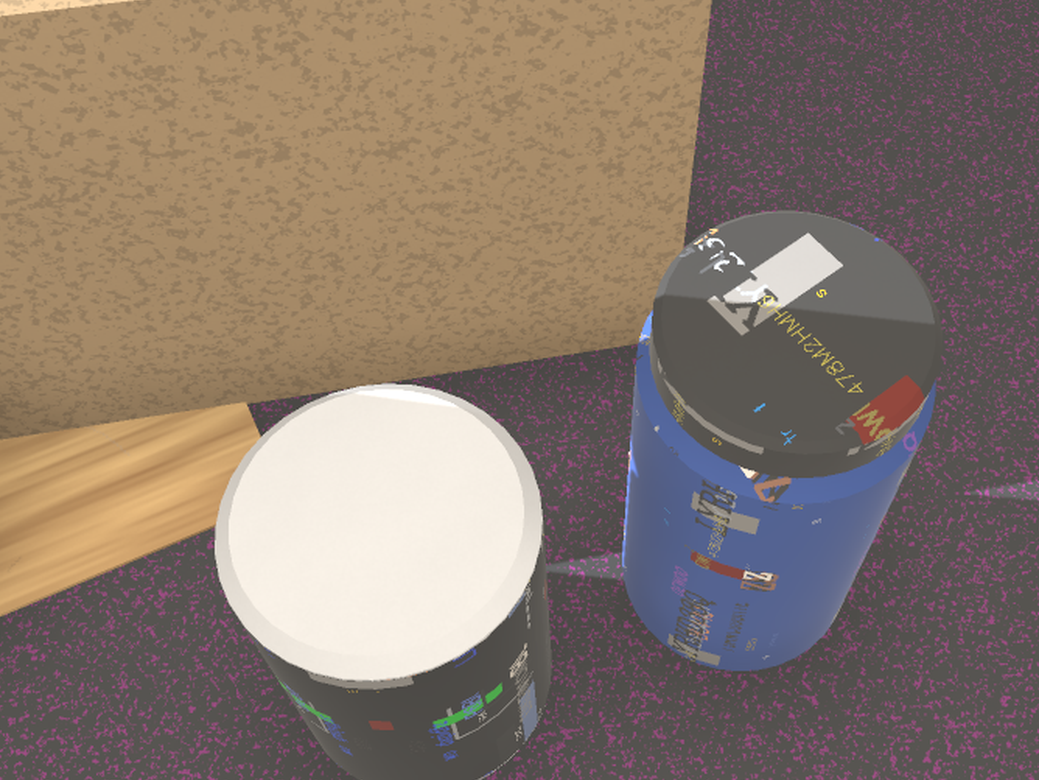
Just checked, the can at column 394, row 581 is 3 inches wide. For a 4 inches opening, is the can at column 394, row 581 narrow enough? Yes.
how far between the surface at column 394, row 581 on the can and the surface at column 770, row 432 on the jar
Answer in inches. 4 inches.
